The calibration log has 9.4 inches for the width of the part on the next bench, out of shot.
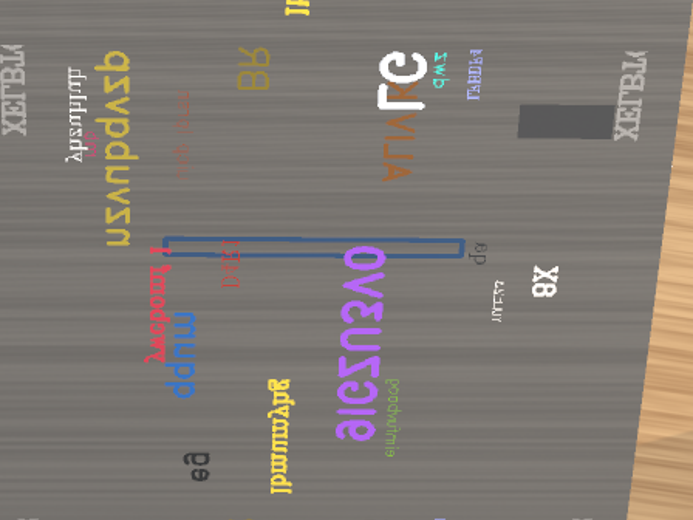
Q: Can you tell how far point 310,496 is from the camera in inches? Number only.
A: 19.1
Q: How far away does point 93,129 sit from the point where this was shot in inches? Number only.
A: 17.3
